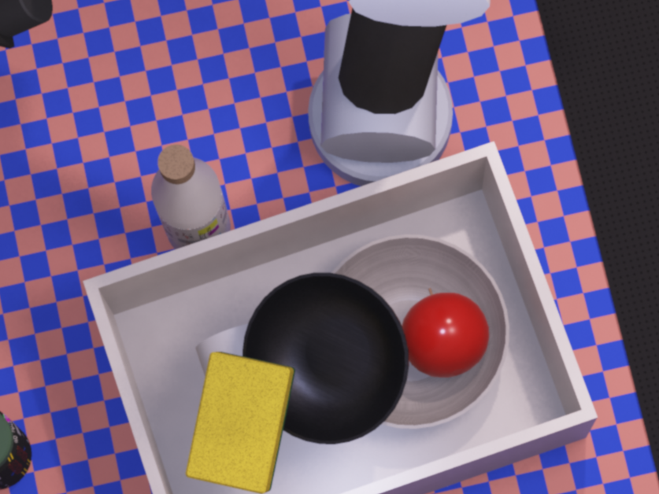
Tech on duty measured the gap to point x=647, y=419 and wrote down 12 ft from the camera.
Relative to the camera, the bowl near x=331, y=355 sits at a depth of 8.8 ft.
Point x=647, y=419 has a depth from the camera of 12 ft.
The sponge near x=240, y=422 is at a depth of 8.6 ft.
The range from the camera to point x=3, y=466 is 8.8 ft.
